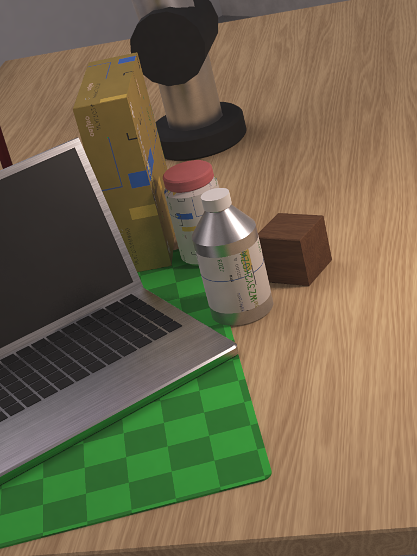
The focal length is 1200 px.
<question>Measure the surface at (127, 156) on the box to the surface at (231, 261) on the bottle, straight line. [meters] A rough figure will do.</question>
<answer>I get 0.21 metres.</answer>
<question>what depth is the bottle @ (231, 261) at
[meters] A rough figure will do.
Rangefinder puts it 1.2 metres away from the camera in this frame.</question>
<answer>1.2 metres.</answer>
